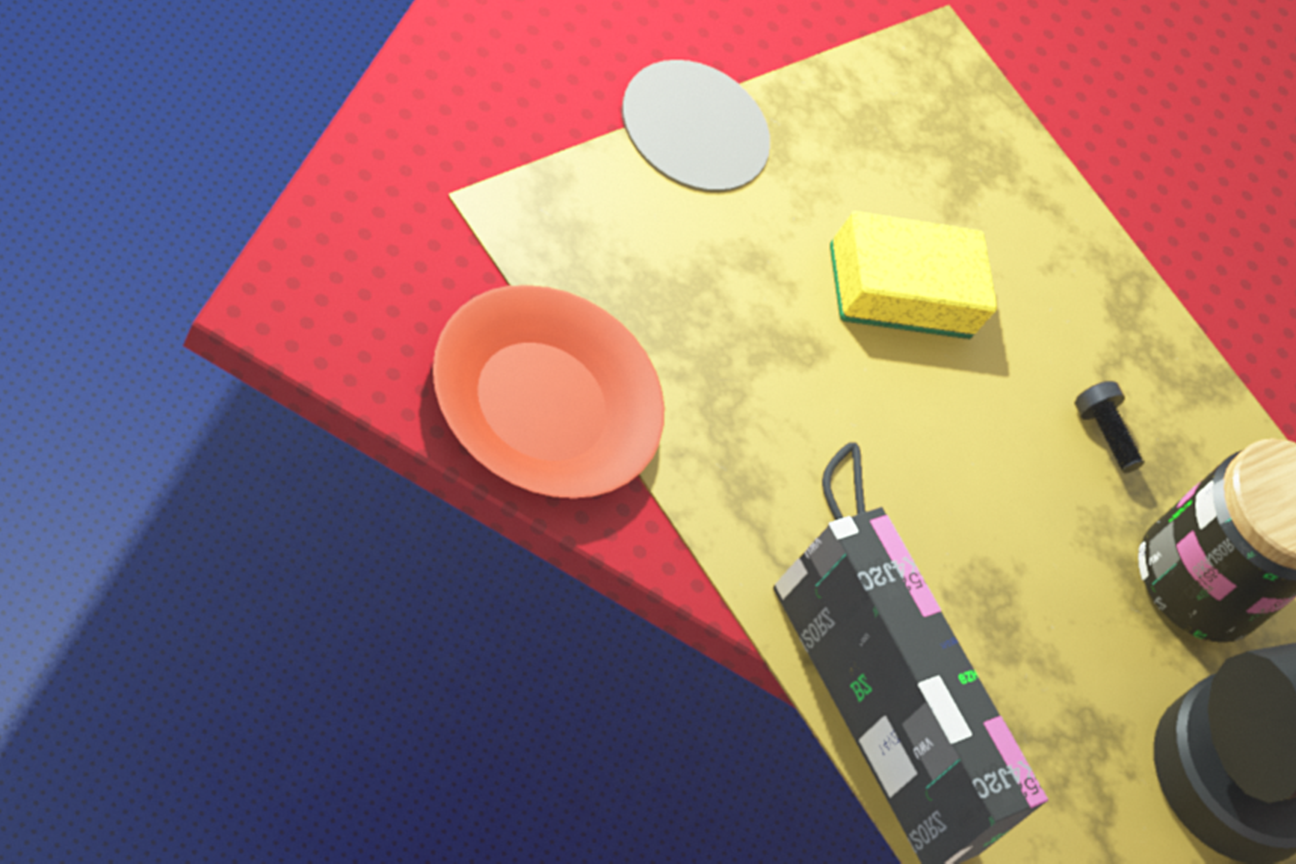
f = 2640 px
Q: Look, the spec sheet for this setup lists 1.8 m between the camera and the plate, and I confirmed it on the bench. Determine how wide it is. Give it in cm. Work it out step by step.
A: Depth: about 180.0 cm (from the question)
Endpoints: (463, 305), (634, 476)
Apparent size = sqrt((634 - 463)^2 + (476 - 305)^2) = 242 px
Physical size = depth * apparent size / focal length = 180.0 * 242 / 2640 = 16.5 cm
